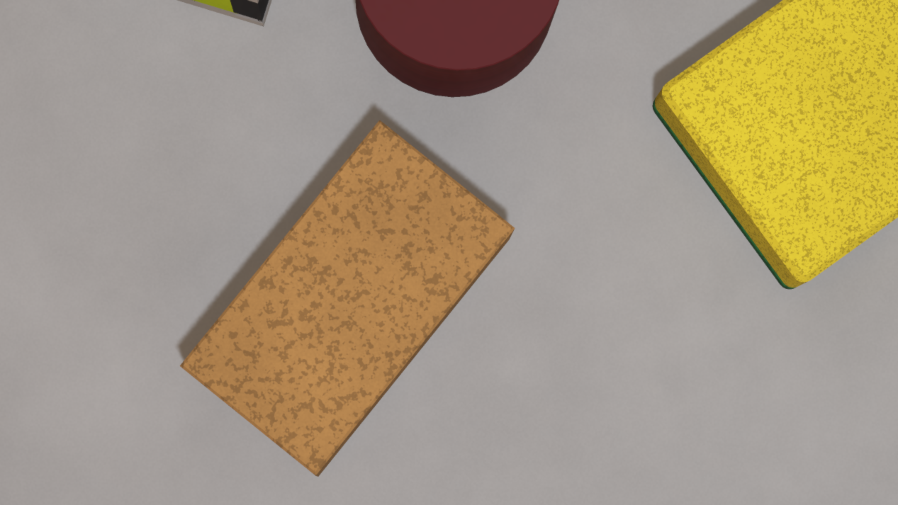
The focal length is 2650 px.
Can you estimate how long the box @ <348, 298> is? Roughly 0.09 m at its longest.
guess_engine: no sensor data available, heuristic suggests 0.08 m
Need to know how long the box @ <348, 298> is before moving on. It measures roughly 0.09 m.
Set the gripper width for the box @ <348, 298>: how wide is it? Looks like 0.05 m.
